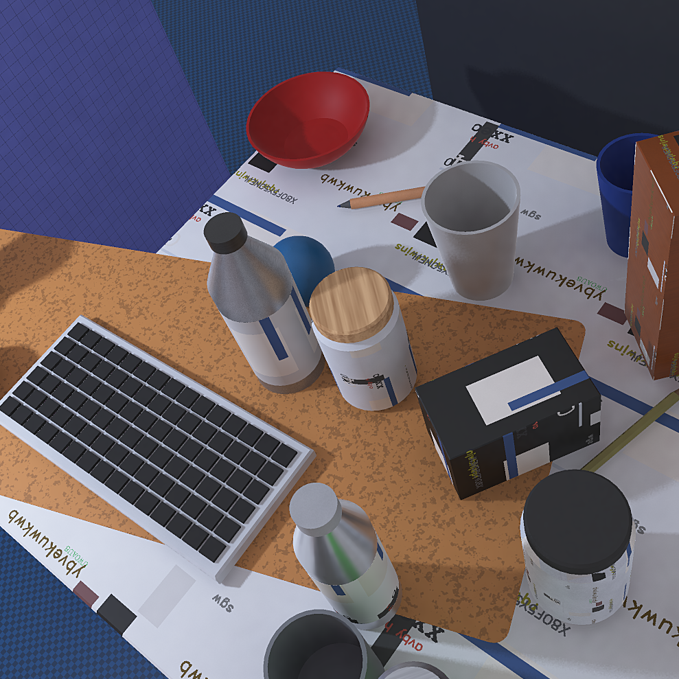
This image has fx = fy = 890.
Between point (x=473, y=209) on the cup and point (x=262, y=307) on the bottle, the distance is 8.8 inches.
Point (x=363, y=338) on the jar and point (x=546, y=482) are 7 inches apart.
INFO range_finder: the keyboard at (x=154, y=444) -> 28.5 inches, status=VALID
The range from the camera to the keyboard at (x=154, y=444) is 28.5 inches.
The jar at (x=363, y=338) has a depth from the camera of 24.8 inches.
